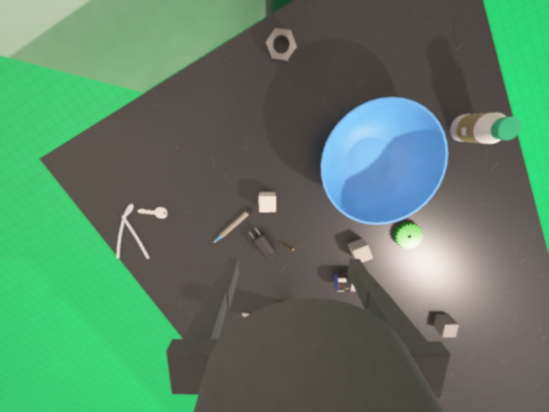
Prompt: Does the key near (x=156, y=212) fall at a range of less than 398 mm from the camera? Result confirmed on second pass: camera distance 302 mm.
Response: yes

